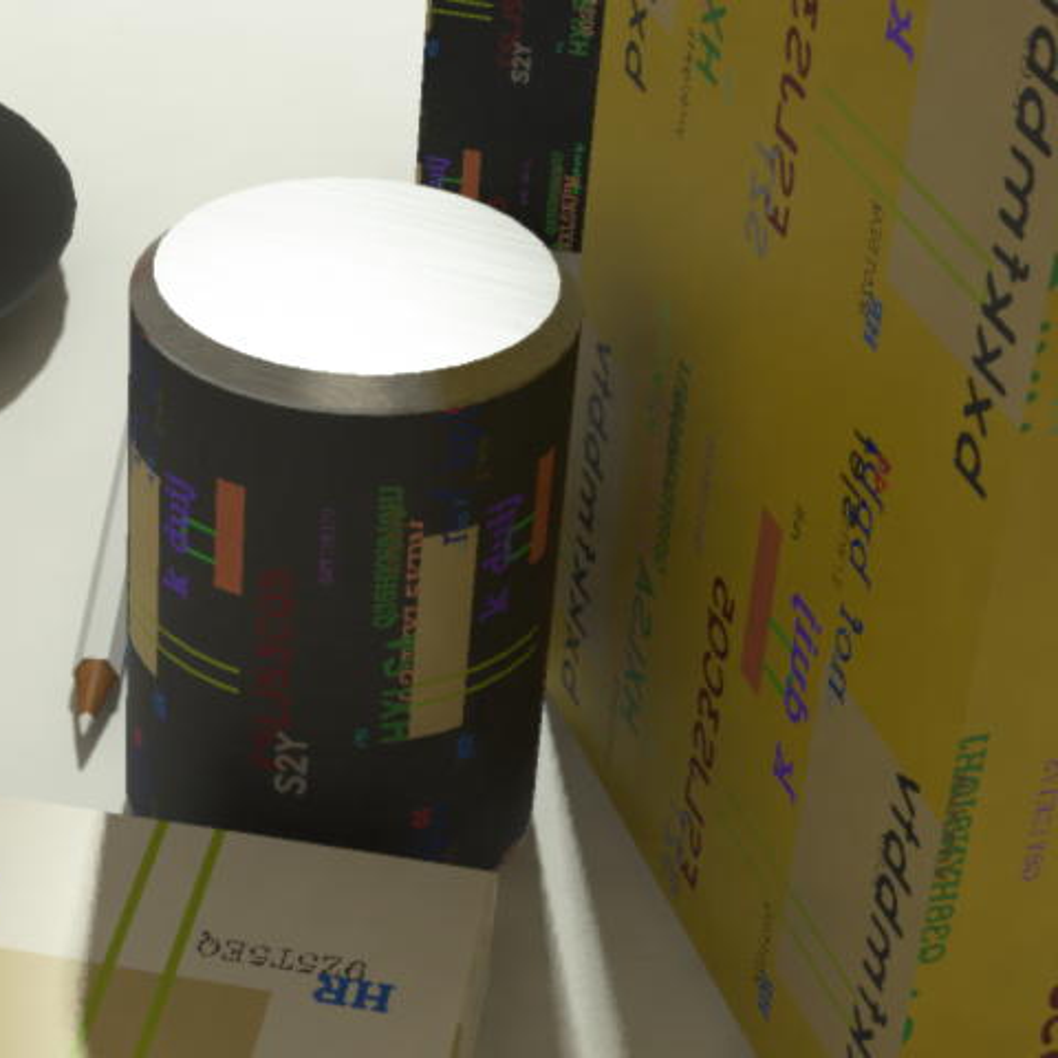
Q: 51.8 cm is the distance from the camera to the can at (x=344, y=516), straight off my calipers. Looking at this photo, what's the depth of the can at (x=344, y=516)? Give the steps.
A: Distance from the camera: about 51.8 cm (your figure)
There's nothing to calculate: the depth is 51.8 cm.
